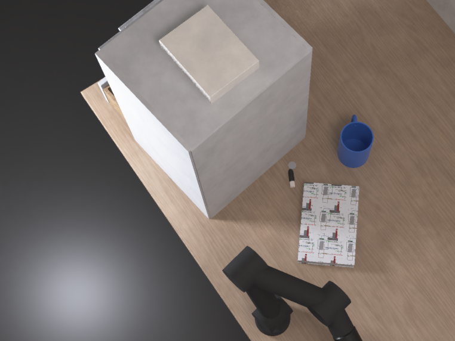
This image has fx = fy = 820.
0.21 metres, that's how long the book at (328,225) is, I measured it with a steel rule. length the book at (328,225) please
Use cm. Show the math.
Physical size ≈ 21.0 cm (from the question)
No estimate is needed, so the answer is 21.0 cm.
